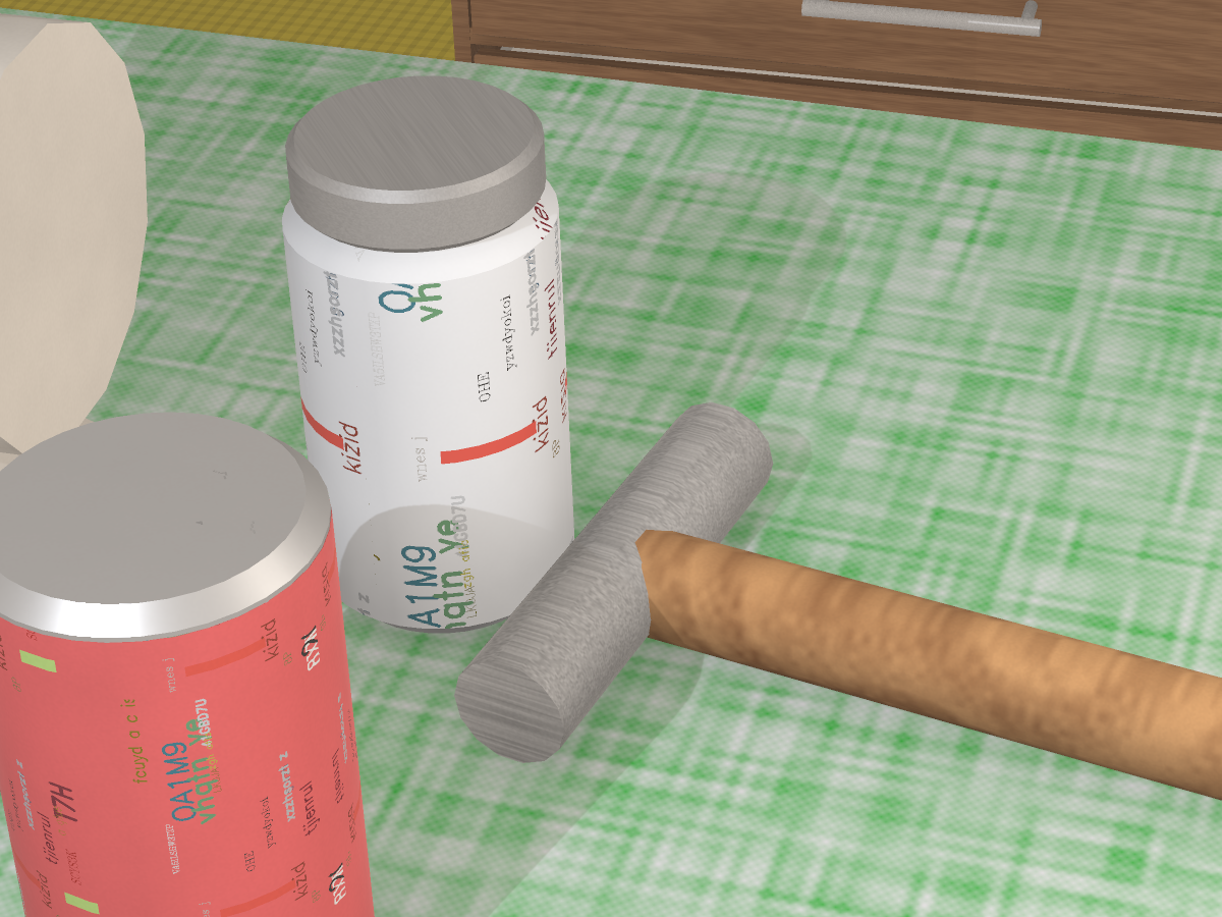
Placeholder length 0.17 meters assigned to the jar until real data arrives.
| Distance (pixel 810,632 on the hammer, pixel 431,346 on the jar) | 0.1 meters. |
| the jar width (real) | 0.06 meters. |
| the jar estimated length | 0.13 meters. |
